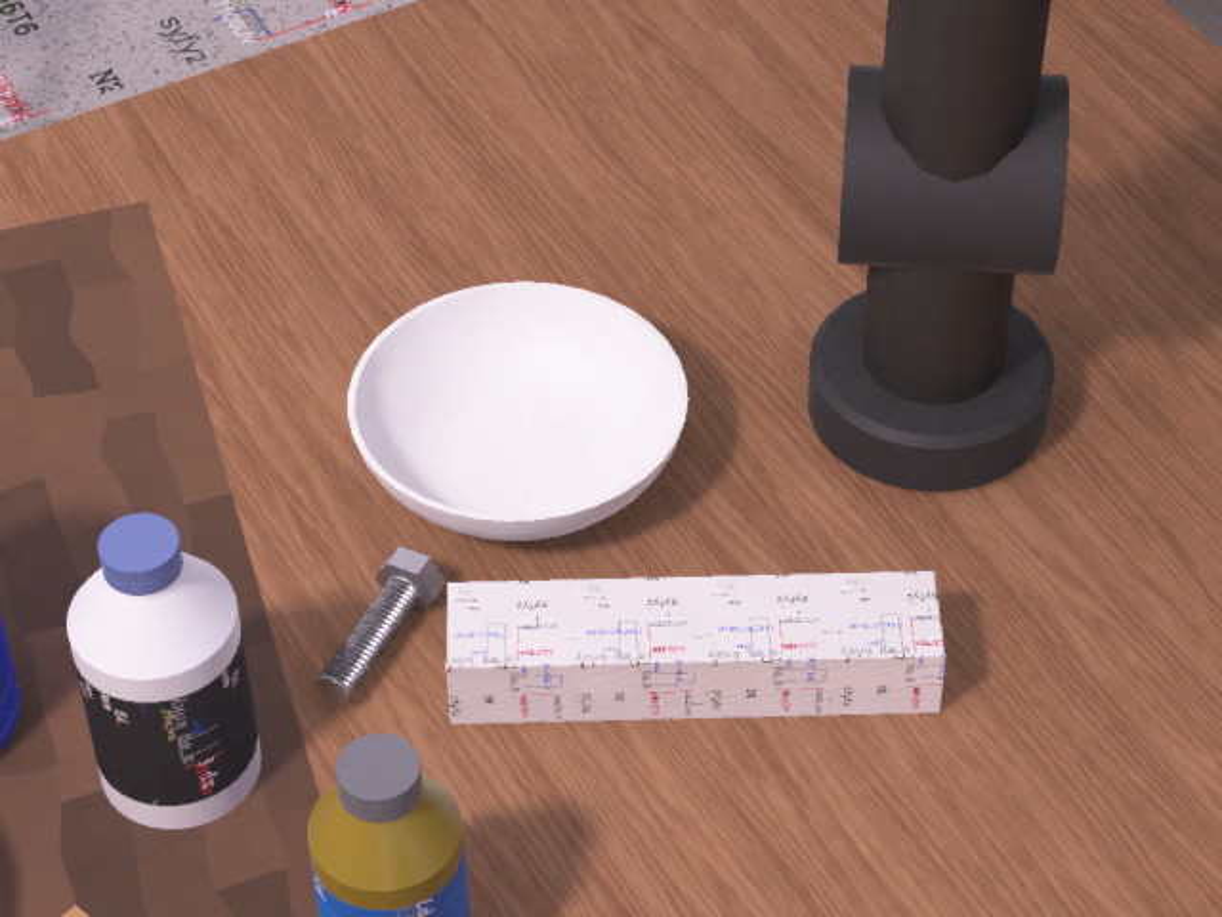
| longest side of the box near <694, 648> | 200 millimetres |
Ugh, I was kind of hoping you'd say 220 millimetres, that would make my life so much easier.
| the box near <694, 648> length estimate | 200 millimetres |
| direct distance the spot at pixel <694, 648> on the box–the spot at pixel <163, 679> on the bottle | 216 millimetres |
